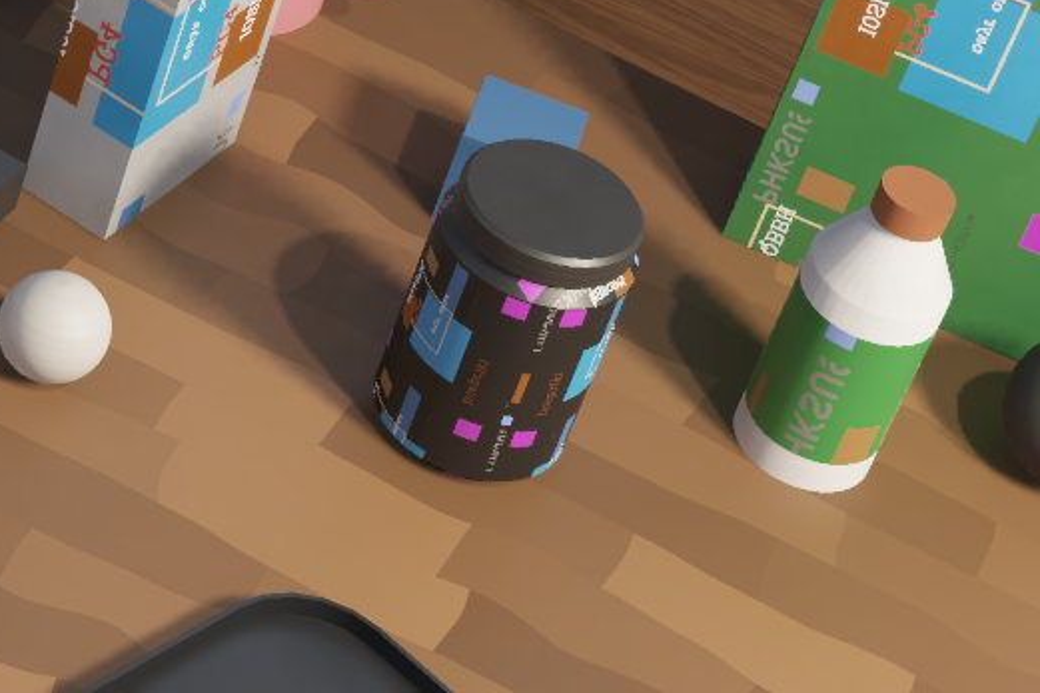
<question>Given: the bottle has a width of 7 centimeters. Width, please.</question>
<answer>From what you told me, 7 centimeters.</answer>
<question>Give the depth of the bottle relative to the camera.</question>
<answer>The depth is 200 centimeters.</answer>
